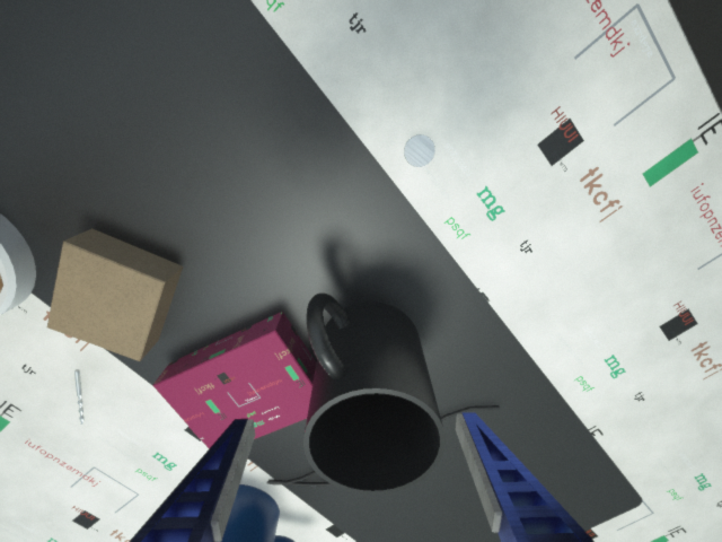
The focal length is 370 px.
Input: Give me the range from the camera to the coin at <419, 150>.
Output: ~23.8 cm
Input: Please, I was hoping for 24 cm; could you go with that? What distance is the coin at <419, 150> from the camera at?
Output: ~23.8 cm
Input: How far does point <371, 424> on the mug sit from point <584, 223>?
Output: ~20.6 cm
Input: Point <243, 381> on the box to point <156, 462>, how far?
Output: ~15.7 cm
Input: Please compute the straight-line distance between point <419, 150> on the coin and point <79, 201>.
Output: ~22.8 cm
